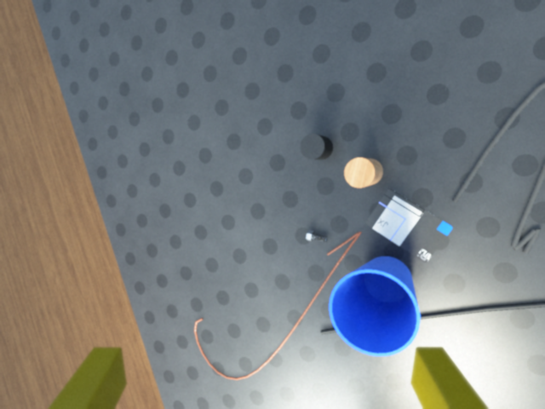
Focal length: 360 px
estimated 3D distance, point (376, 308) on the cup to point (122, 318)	169.2 centimeters.
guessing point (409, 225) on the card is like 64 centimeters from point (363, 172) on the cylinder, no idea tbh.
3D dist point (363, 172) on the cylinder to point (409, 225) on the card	10.2 centimeters.
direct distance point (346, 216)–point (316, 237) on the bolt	4.8 centimeters.
